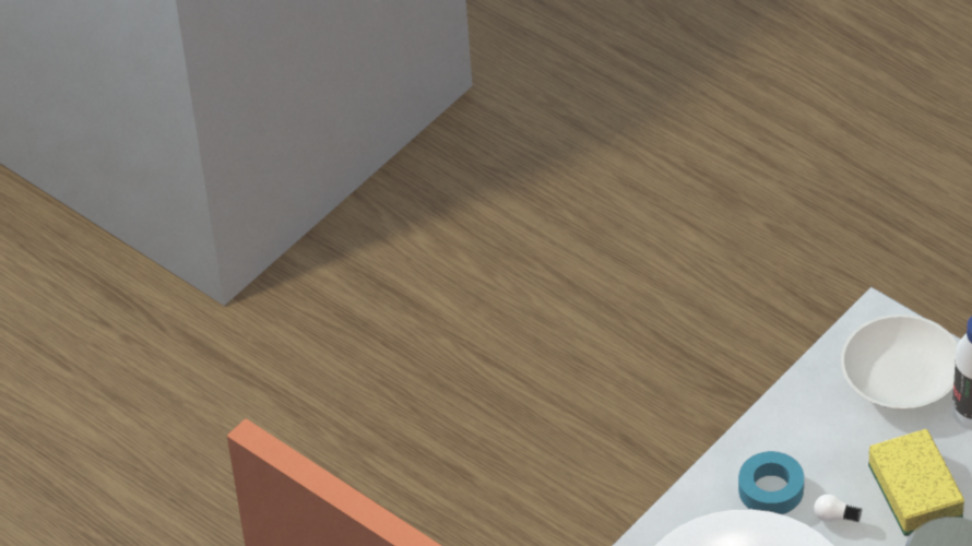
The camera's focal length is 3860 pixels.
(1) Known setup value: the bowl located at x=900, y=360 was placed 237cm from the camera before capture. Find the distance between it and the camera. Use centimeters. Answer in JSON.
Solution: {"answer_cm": 237}
